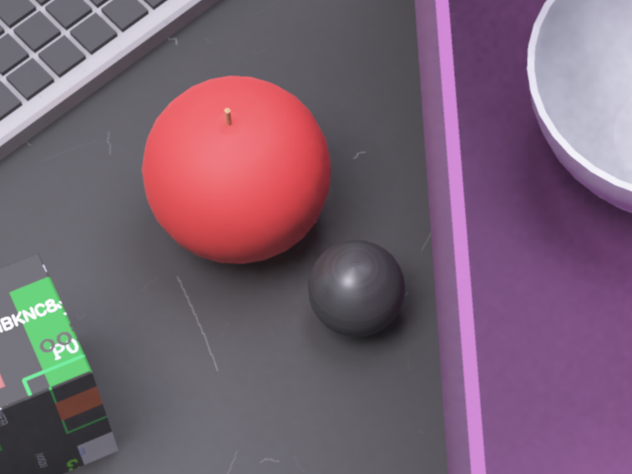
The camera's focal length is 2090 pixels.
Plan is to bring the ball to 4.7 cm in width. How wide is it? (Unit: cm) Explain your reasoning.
Distance from the camera ≈ 91.2 cm
Endpoints: (308, 288), (404, 288)
Apparent size = 404 − 308 = 96 px
Real size = distance from the camera × apparent size / focal length = 91.2 × 96 / 2090 = 4.2 cm
